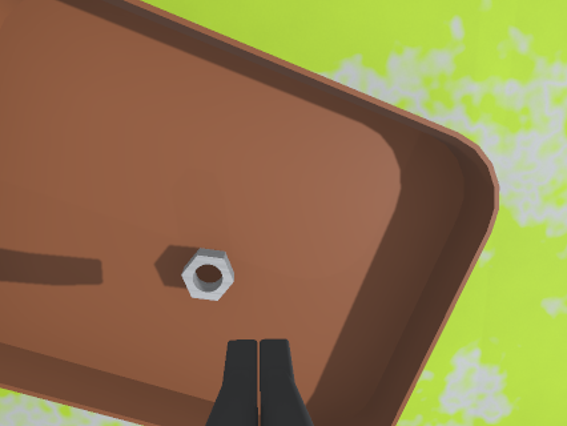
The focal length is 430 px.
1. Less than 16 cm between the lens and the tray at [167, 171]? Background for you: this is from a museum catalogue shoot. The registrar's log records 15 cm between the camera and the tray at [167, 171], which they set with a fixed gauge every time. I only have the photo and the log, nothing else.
yes
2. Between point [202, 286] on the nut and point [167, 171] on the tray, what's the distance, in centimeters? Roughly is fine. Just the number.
4
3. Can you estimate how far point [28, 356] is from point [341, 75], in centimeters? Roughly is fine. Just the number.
15
